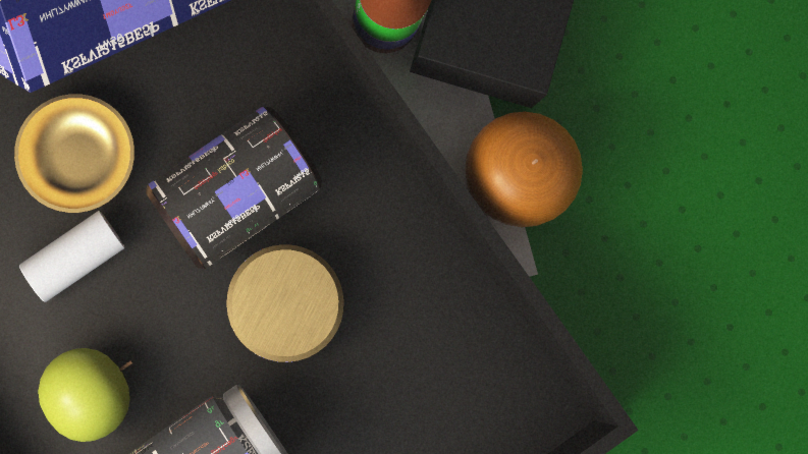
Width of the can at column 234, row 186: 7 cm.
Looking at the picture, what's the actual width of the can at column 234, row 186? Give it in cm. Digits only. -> 7
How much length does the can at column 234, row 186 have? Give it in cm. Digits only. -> 10.6
